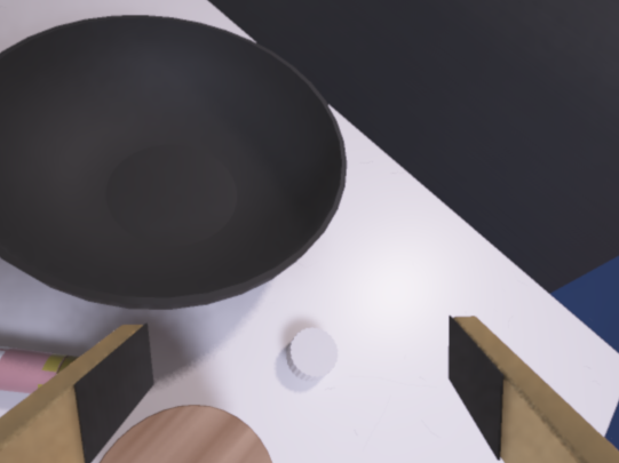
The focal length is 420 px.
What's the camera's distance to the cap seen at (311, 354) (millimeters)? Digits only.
219

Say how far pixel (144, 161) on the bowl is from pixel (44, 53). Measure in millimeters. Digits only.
76

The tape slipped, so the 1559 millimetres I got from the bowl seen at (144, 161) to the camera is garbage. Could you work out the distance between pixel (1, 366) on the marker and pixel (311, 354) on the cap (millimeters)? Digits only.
139

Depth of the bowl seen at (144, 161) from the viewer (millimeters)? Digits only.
267

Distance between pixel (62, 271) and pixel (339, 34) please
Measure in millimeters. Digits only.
509

